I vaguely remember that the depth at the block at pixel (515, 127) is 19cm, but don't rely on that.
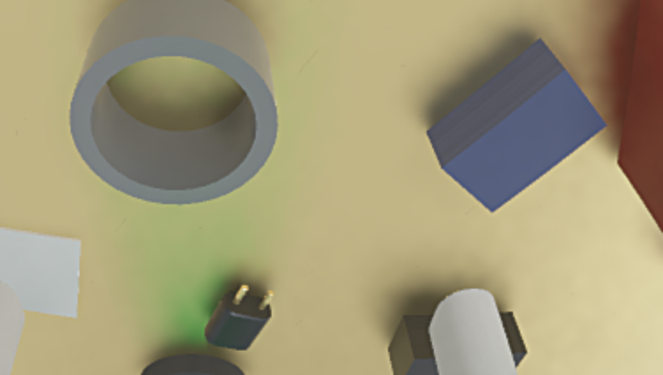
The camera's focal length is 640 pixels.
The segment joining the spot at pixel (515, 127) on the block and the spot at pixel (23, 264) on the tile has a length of 32cm.
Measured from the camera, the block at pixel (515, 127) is 33cm away.
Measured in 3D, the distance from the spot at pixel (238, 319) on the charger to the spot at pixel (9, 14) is 25cm.
